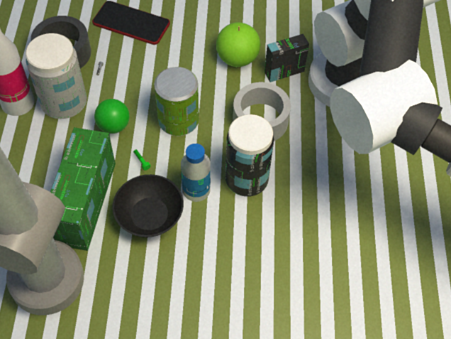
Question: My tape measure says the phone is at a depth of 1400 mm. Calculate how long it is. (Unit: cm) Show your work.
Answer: Depth ≈ 140.0 cm (given)
Endpoints: (98, 11), (164, 33)
Span in the image = sqrt((164 - 98)^2 + (33 - 11)^2) = 70 px
Focal length ≈ 700 px
Actual span = depth * span in the image / focal length = 140.0 * 70 / 700 = 14.0 cm
